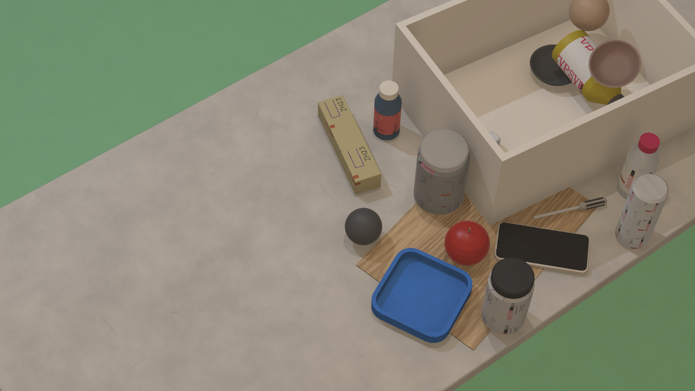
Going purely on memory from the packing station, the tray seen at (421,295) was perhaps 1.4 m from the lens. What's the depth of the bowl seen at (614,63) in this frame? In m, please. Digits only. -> 1.9
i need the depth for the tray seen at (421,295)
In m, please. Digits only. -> 1.7
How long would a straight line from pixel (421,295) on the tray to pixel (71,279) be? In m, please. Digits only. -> 0.5
